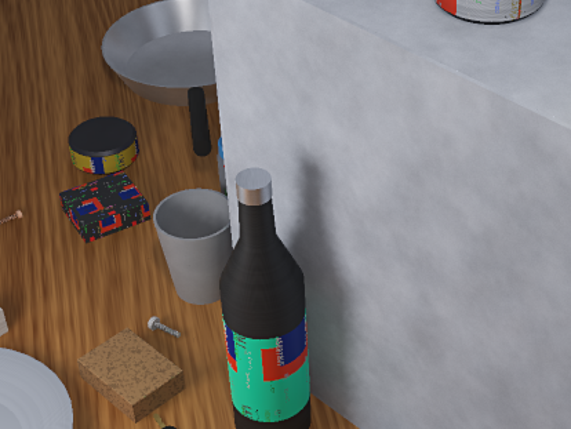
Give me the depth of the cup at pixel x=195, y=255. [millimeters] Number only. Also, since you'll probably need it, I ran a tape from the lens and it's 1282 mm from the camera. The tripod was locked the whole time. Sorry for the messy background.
1282
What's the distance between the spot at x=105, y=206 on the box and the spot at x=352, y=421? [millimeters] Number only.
426
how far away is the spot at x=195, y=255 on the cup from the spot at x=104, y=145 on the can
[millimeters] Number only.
300
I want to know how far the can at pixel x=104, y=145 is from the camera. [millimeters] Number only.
1520
